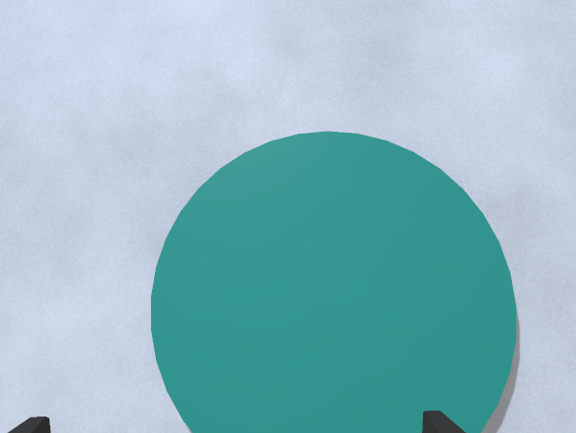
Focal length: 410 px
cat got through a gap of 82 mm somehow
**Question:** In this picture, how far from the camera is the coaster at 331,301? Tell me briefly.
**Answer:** Roughly 114 mm from the viewpoint.

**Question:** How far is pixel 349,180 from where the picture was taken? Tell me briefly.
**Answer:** About 121 mm from the camera.

